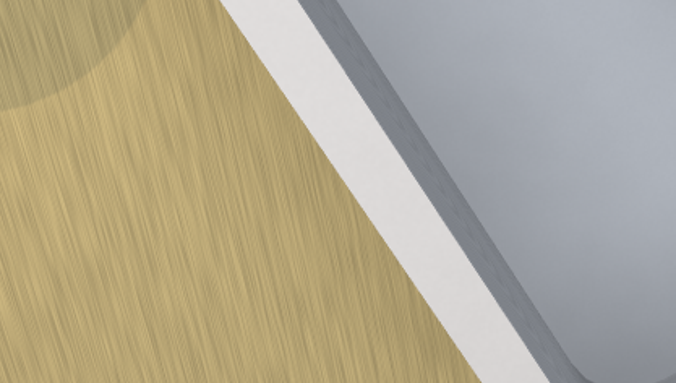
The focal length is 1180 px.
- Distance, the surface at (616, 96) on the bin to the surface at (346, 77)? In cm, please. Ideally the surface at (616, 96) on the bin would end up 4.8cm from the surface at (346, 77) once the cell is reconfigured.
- Roughly 10cm
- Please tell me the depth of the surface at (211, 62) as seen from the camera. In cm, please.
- Roughly 22.5cm
